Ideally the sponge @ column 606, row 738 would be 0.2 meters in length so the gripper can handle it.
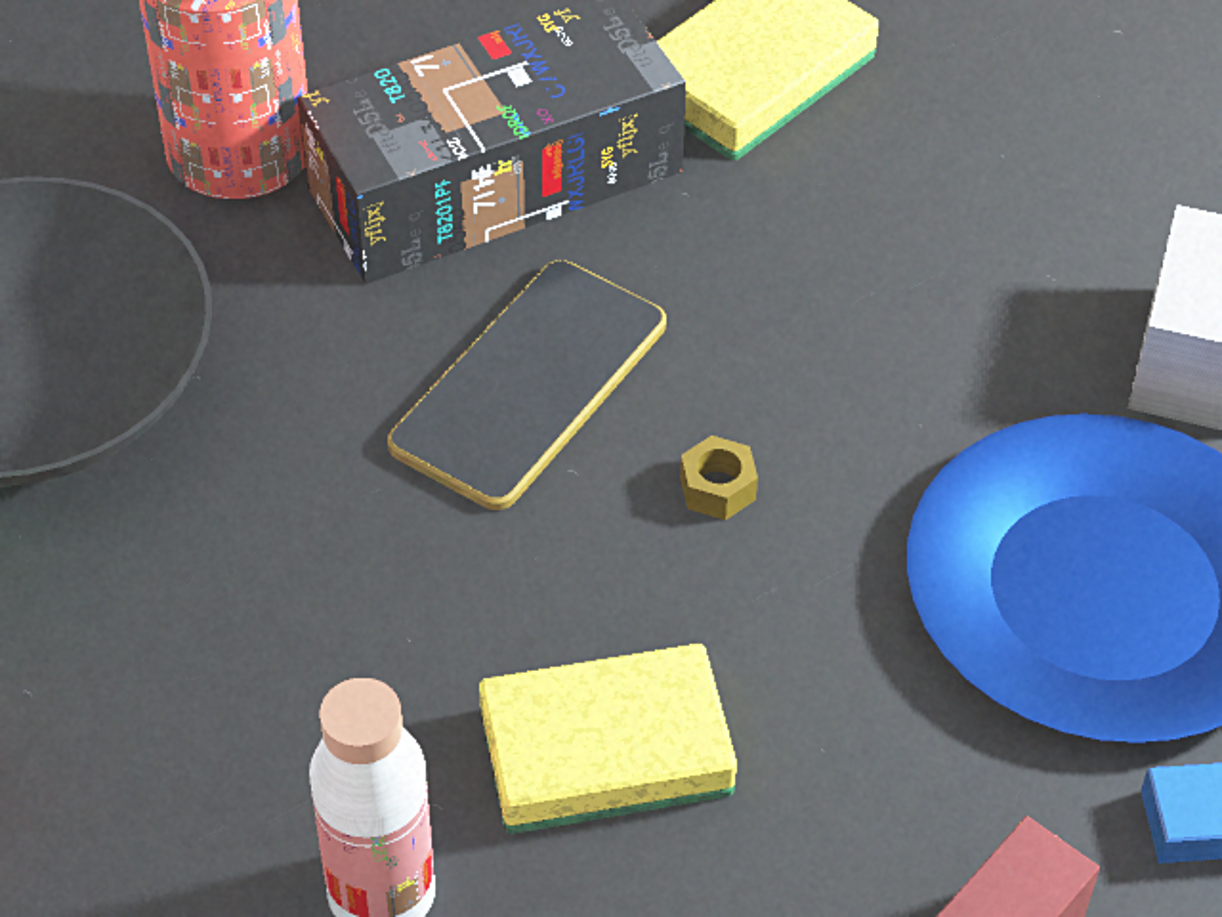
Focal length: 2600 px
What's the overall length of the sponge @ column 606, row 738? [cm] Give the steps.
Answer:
Distance from the camera ~ 108.6 cm
Edges: (492, 757), (722, 717)
Size in pixels = sqrt((722 - 492)**2 + (757 - 717)**2) = 233 px
Actual size = distance from the camera * size in pixels / focal length = 108.6 * 233 / 2600 = 9.7 cm
